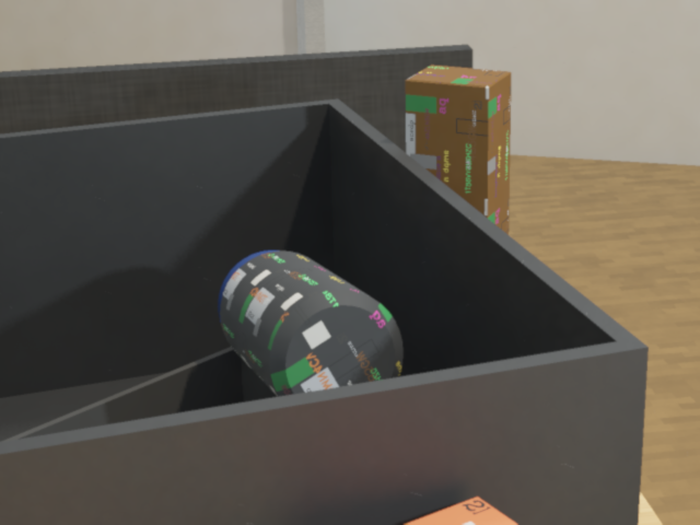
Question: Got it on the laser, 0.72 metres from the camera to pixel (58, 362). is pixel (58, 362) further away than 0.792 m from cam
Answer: no

